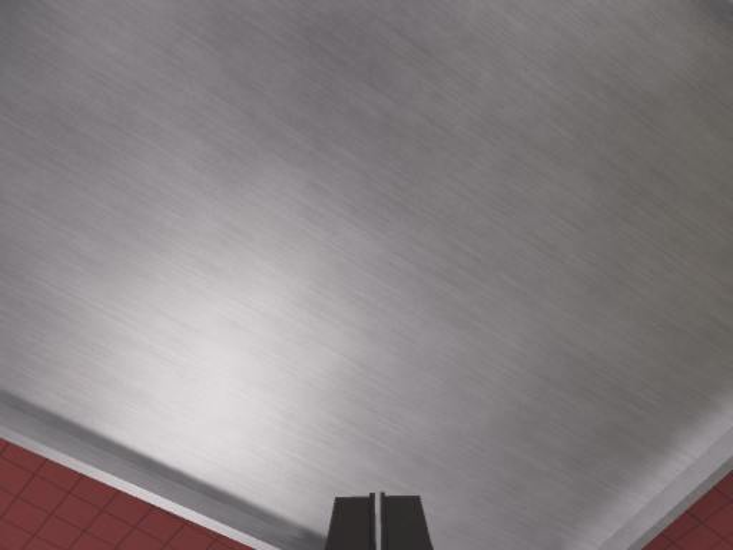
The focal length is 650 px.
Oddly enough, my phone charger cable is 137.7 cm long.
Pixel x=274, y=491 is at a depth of 24.6 cm.
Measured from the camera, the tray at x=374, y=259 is 20.5 cm away.
